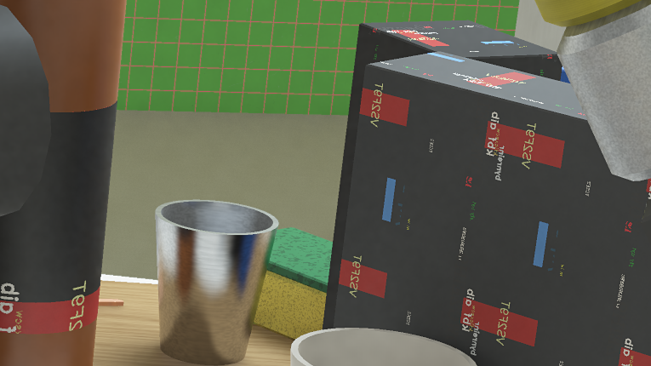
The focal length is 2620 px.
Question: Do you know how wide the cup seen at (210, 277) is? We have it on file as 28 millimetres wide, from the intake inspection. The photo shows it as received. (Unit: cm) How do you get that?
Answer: Actual size = 2.8 cm (from the question)
Answer: 2.8 cm
